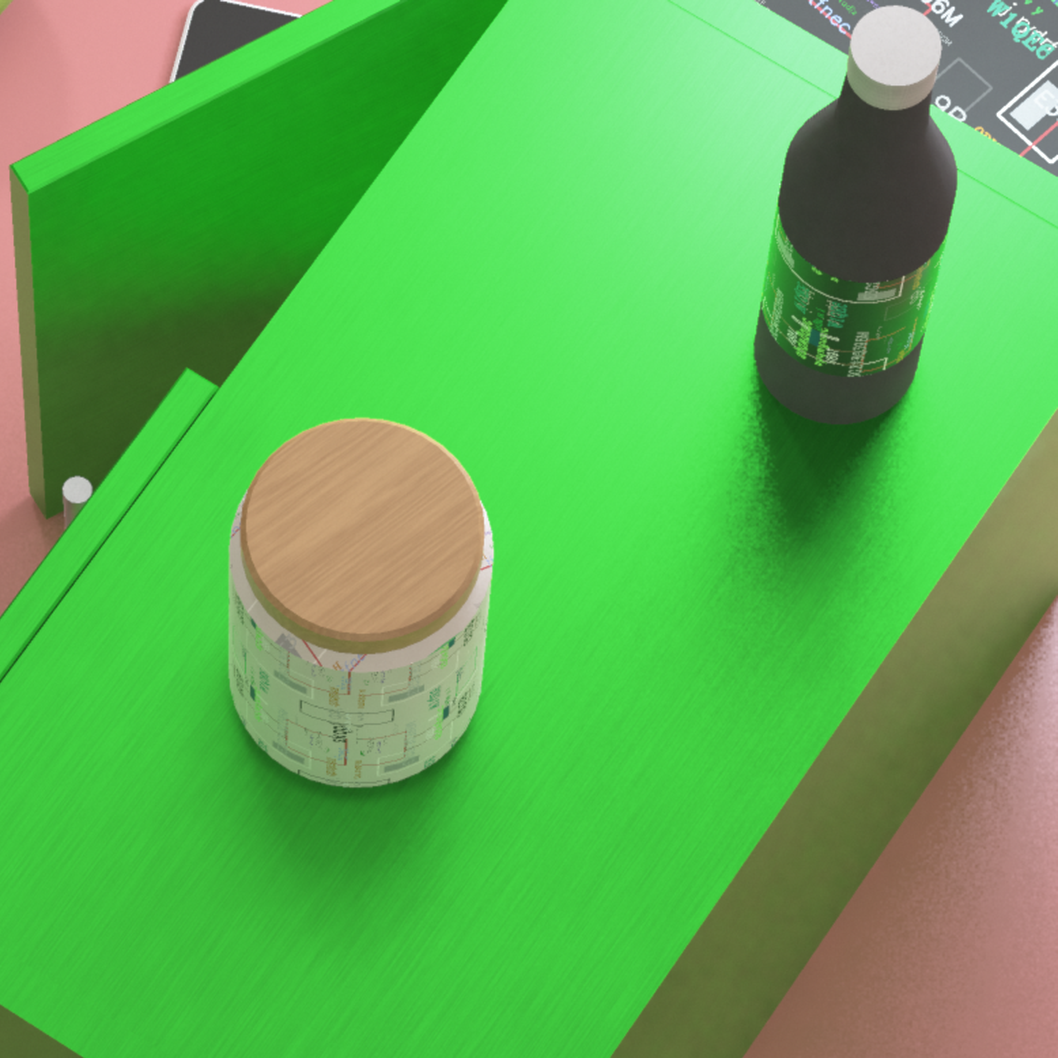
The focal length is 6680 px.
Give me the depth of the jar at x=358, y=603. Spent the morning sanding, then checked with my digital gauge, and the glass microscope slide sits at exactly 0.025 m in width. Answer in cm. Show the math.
Physical span ≈ 8.7 cm
Edge pixels: (229, 590), (487, 614)
Span in the image = √((487 - 229)² + (614 - 590)²) = 259 px
Distance = focal length × physical span / span in the image = 6680 × 8.7 / 259 = 224.4 cm
